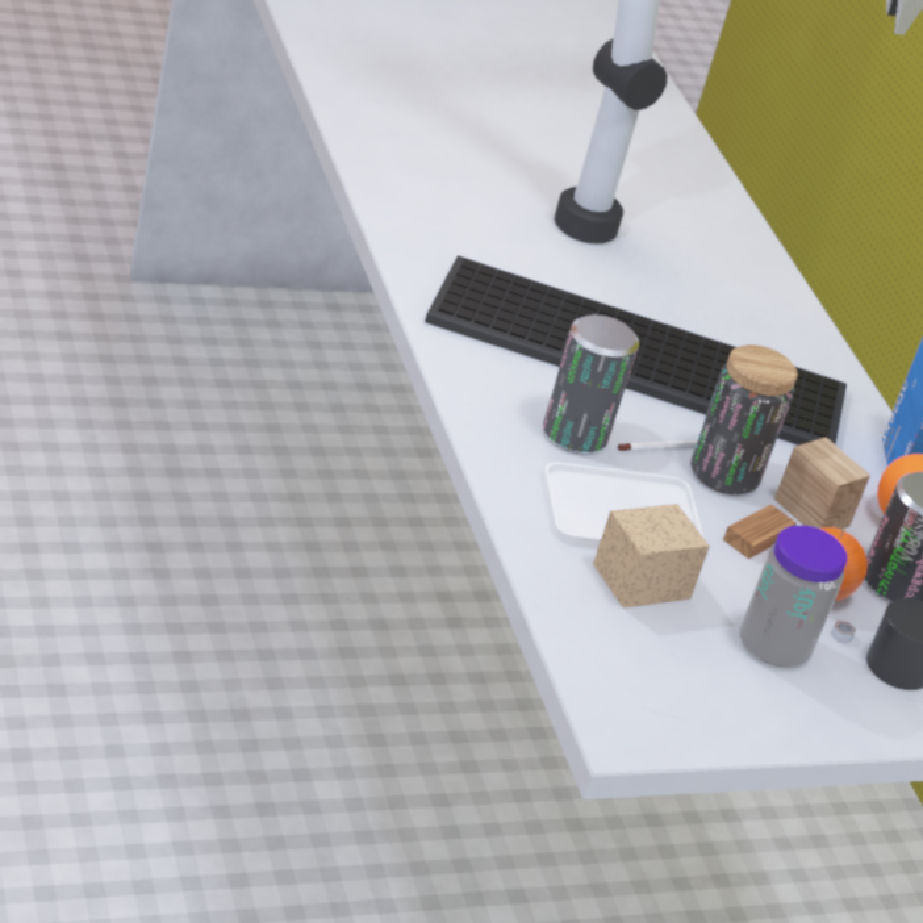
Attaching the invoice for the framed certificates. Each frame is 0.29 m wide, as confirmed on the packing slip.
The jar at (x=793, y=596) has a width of 0.07 m.
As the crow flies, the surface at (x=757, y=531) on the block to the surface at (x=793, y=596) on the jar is 0.19 m.
